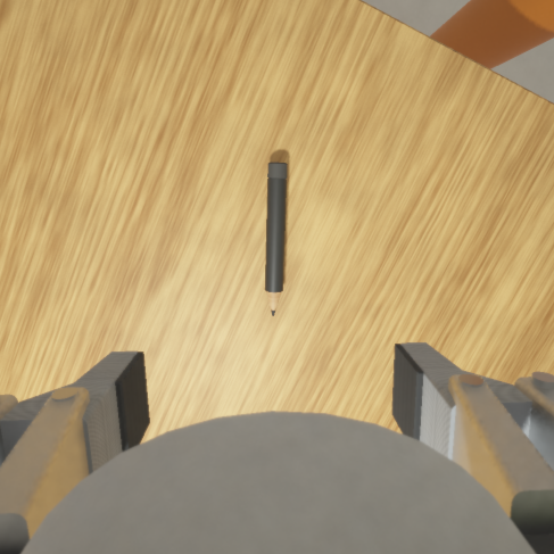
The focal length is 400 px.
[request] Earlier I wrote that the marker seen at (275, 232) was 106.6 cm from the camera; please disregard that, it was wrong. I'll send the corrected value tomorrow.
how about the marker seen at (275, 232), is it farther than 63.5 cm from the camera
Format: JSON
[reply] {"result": false}
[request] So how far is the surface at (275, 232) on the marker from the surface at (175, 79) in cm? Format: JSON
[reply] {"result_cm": 13.5}
